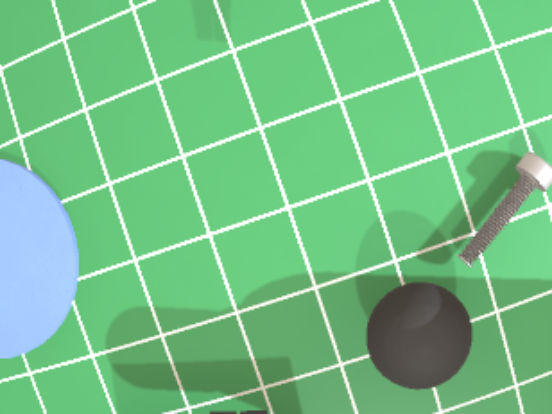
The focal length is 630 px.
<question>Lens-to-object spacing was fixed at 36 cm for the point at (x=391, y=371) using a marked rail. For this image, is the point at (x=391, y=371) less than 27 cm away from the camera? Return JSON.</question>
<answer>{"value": false}</answer>
